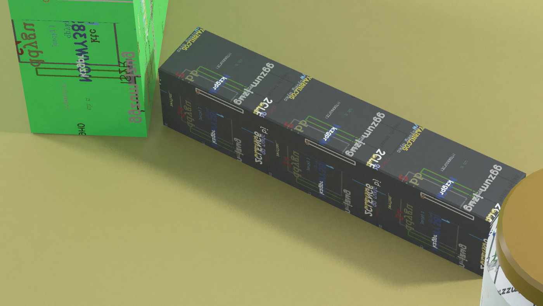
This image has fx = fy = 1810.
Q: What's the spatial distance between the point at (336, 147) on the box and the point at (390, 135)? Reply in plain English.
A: A straight line from the point at (336, 147) on the box to the point at (390, 135) would be 2.8 centimetres long.
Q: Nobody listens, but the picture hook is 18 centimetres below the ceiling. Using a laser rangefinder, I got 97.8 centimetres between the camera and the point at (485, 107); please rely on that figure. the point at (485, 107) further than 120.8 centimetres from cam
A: No
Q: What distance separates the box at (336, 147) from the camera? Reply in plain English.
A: The camera sees the box at (336, 147) at a depth of 90.1 centimetres.
